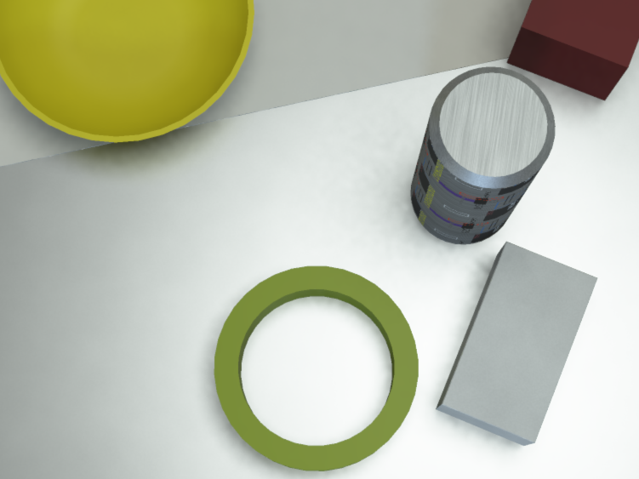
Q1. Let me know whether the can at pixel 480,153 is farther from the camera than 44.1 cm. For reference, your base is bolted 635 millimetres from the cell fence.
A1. yes

